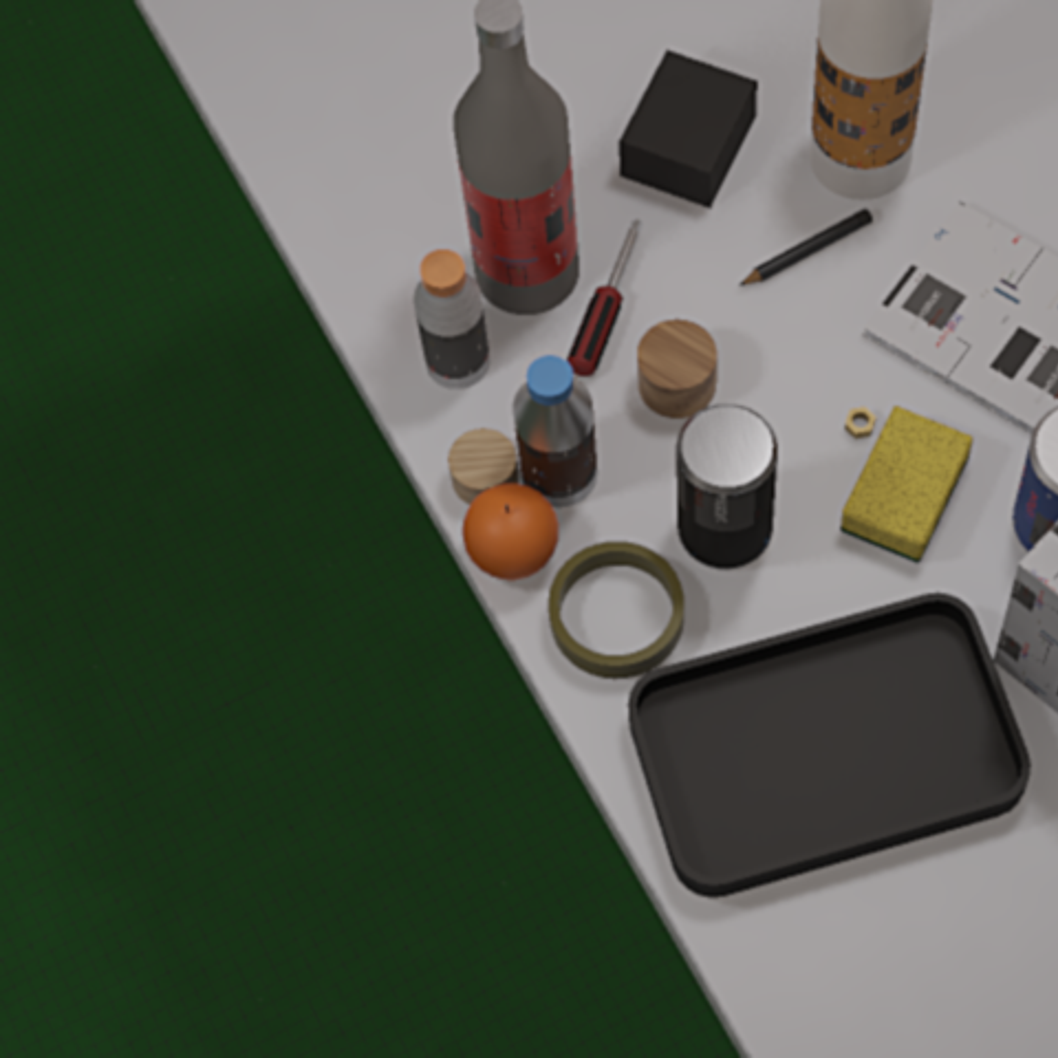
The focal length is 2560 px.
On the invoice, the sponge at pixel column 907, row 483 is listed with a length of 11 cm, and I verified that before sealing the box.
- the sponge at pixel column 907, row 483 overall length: 11 cm
